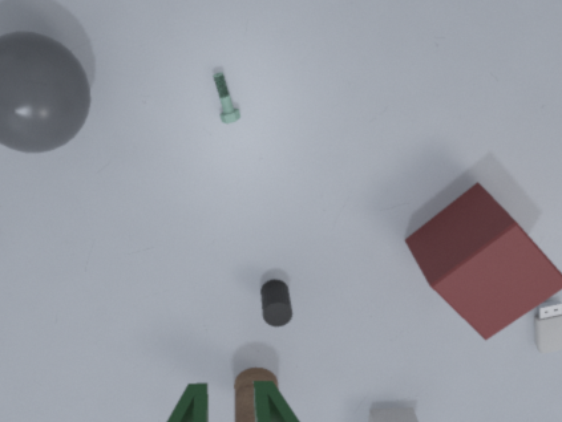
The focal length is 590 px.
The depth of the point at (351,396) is 41.7 centimeters.
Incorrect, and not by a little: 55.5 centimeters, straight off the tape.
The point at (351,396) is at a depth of 55.5 centimeters.
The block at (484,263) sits 41.5 centimeters from the camera.
